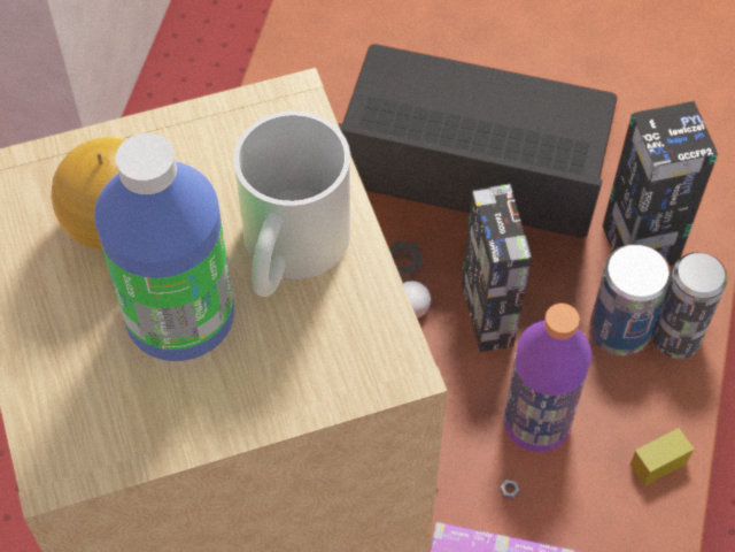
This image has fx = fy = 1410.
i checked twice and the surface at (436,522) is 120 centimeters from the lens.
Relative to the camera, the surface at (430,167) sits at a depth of 129.8 centimeters.
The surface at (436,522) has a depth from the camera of 120 centimeters.
